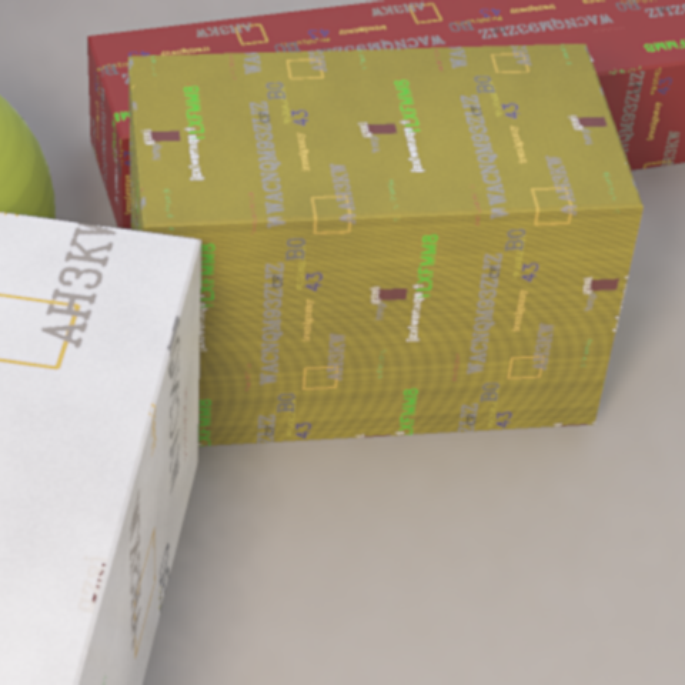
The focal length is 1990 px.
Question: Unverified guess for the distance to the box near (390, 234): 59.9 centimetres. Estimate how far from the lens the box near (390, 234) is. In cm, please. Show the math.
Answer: True size: about 10.2 cm
Opposite edges: (202, 250), (636, 238)
Size in pixels = sqrt((636 - 202)^2 + (250 - 238)^2) = 434 px
Distance = focal length * true size / size in pixels = 1990 * 10.2 / 434 = 46.8 cm
